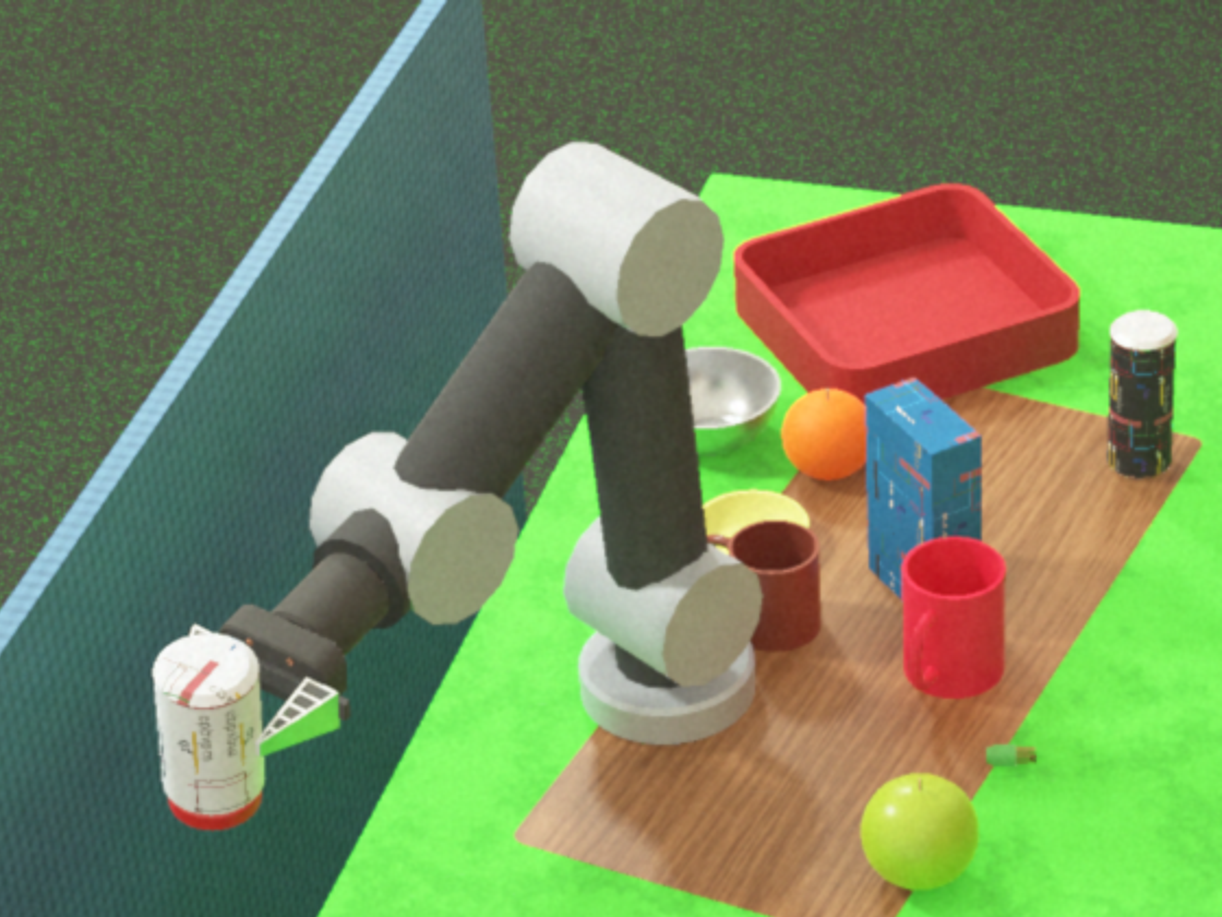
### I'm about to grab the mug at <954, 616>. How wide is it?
Close to 0.08 m.

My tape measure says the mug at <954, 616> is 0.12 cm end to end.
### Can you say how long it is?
Roughly 0.12 m. The 0.12 cm figure must have the wrong number or unit.

